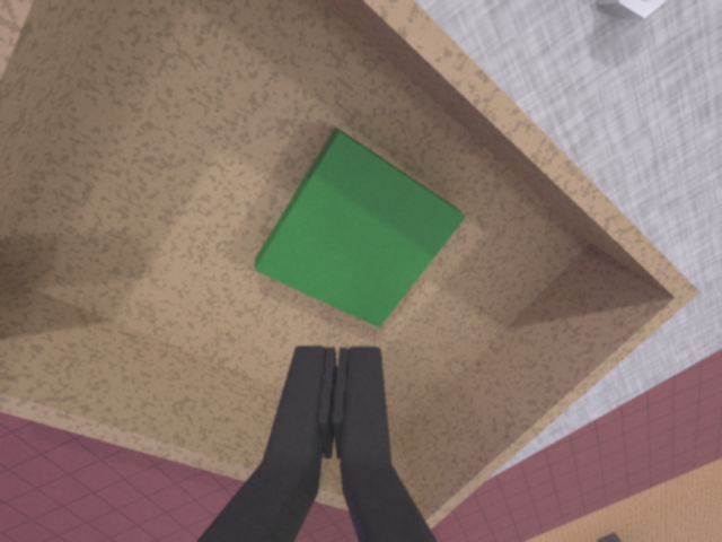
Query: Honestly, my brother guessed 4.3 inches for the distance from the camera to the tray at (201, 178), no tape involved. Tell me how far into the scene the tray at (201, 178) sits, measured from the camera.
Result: About 5.4 inches
